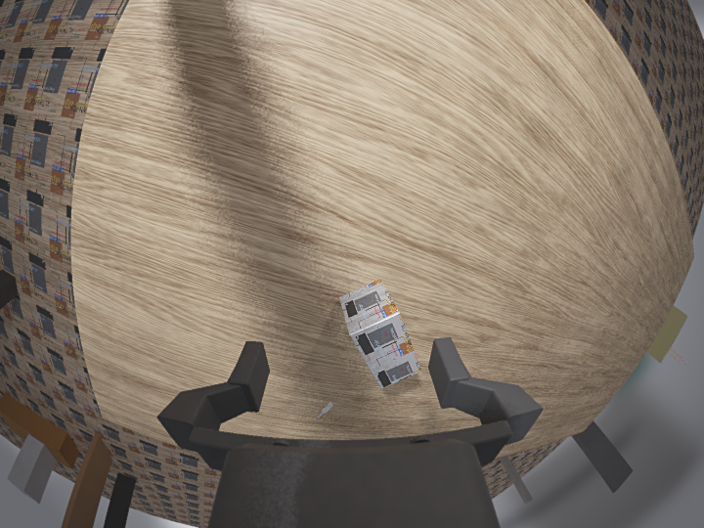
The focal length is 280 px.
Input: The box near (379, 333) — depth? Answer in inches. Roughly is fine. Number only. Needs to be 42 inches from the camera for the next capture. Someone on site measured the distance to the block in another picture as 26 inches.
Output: 10
